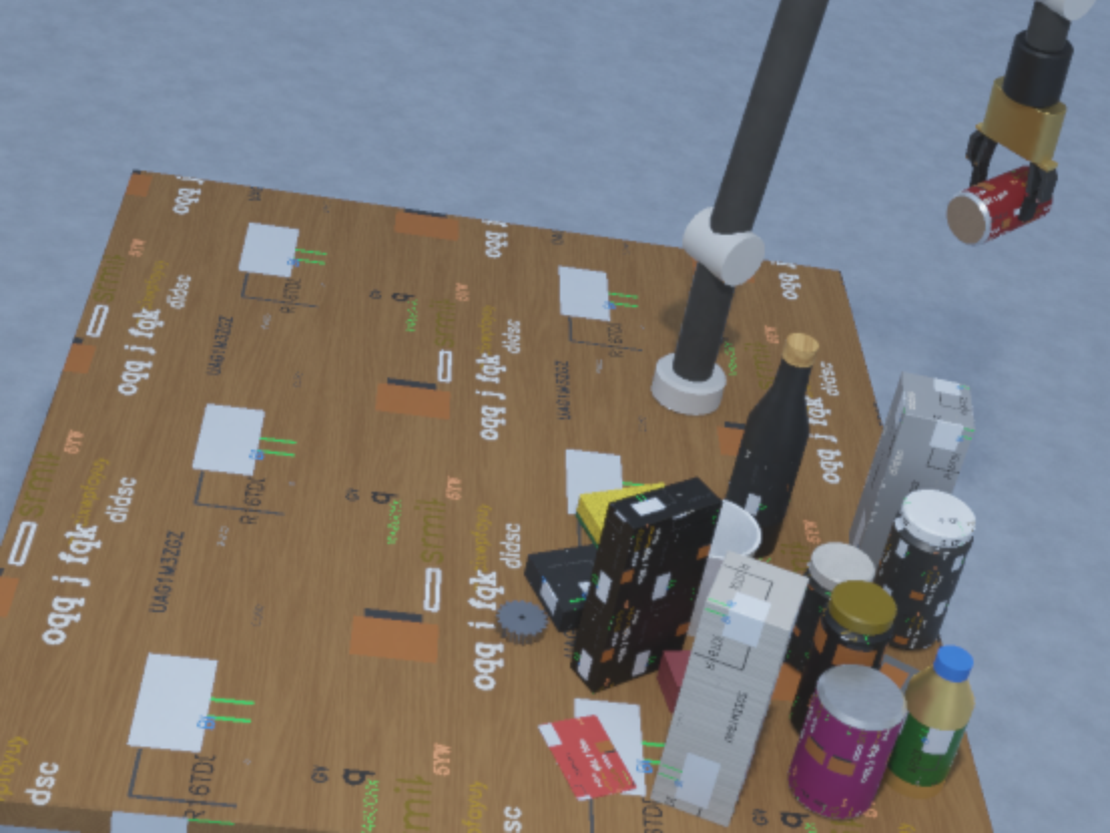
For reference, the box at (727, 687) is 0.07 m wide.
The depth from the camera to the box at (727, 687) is 1.51 m.
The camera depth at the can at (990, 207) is 2.25 m.
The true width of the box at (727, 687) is 0.07 m.
